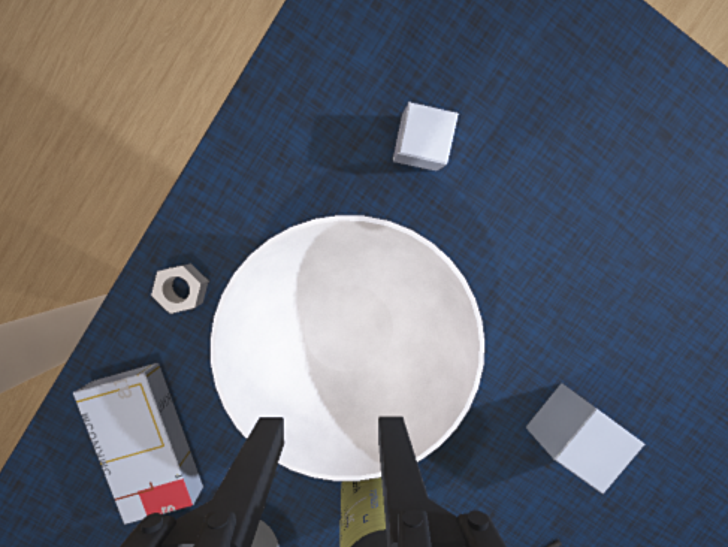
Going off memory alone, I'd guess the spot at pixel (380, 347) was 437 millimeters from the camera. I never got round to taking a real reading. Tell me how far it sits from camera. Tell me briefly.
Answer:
Approximately 317 millimeters.
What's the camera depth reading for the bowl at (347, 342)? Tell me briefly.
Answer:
Maybe 315 millimeters.
